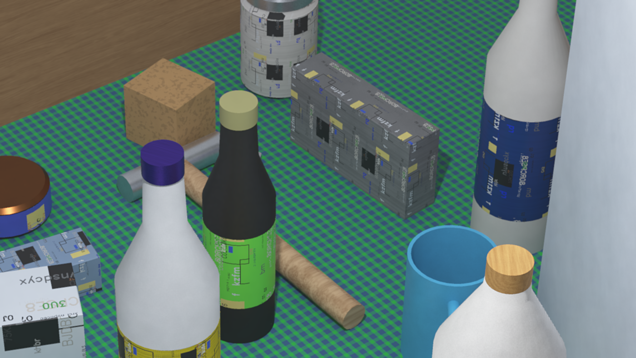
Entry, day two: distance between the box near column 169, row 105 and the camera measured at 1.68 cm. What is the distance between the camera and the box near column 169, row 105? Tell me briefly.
Roughly 1.68 m. The 1.68 cm figure must have the wrong number or unit.
